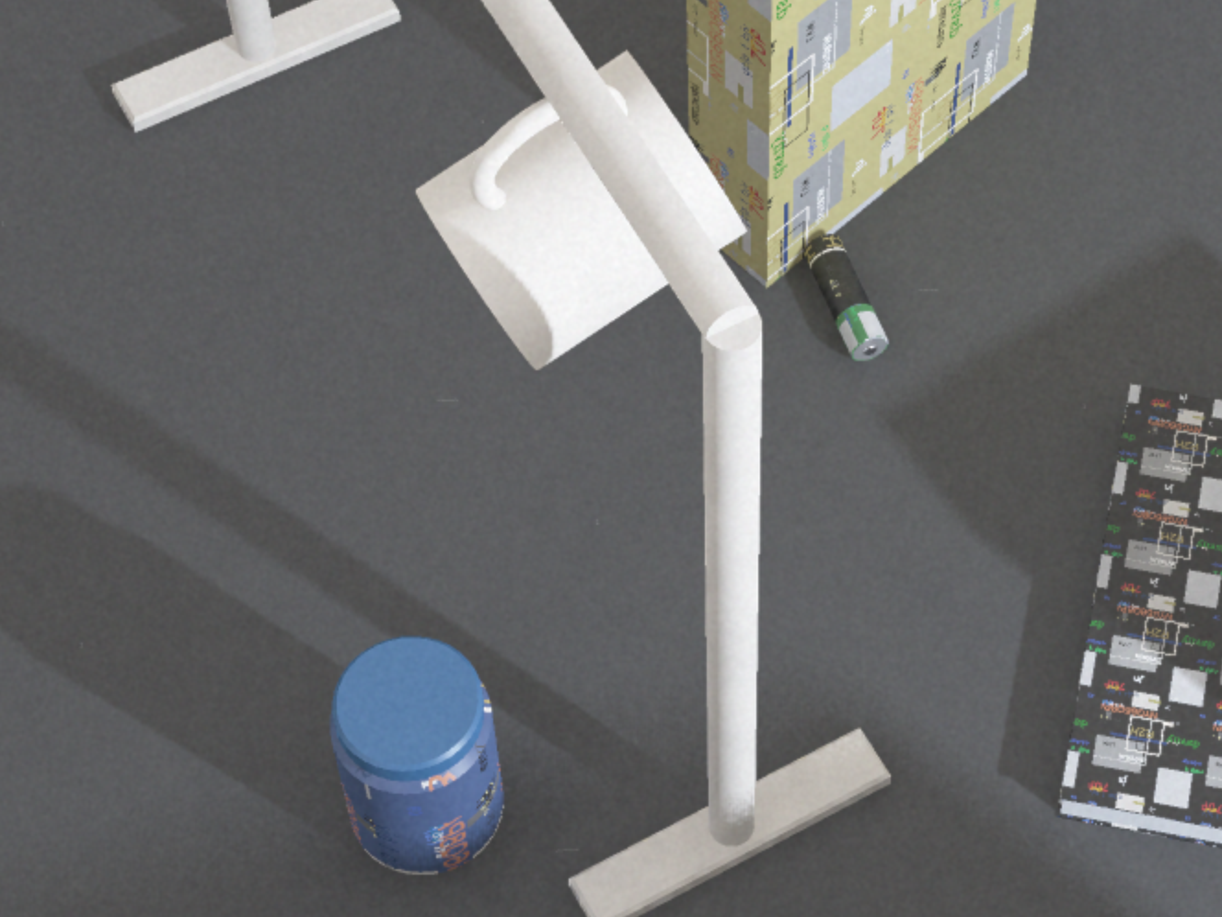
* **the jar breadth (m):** 0.07
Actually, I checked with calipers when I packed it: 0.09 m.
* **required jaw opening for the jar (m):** 0.09
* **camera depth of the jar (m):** 1.84
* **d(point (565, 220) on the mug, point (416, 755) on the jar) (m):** 0.38
